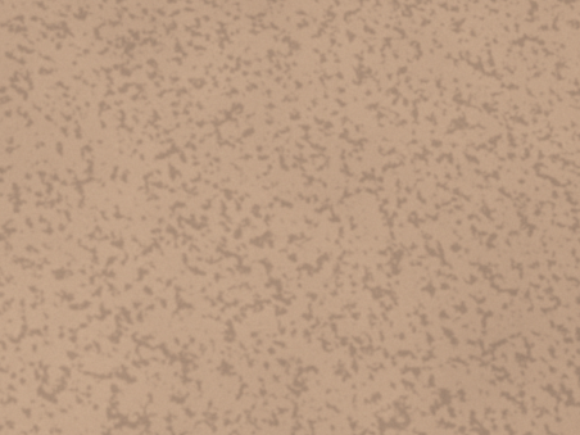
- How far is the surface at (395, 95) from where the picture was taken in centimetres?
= 38
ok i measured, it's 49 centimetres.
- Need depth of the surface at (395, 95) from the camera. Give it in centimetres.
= 49
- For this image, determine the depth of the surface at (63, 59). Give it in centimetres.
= 46.2
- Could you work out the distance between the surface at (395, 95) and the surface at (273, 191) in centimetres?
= 5
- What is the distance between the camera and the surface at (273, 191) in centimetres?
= 46.3
